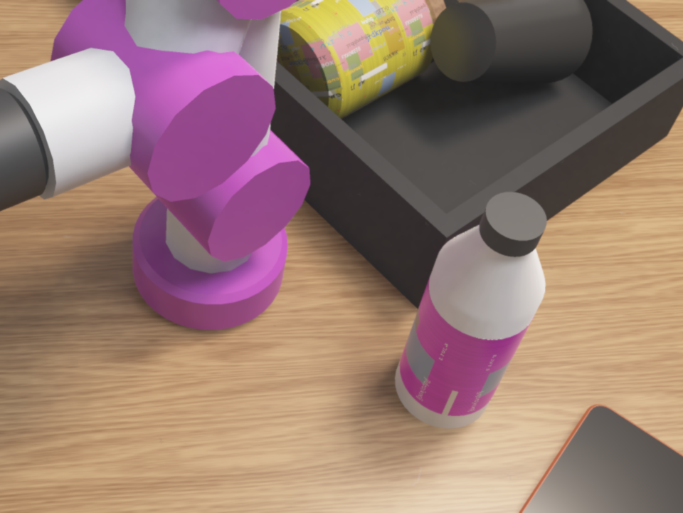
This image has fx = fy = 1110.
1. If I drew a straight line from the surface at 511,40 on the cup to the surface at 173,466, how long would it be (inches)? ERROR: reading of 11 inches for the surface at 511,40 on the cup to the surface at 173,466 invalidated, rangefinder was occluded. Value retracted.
13.8 inches
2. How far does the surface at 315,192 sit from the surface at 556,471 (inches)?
9.1 inches
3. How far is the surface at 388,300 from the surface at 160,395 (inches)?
6.2 inches
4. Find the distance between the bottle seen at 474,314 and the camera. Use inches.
21.9 inches
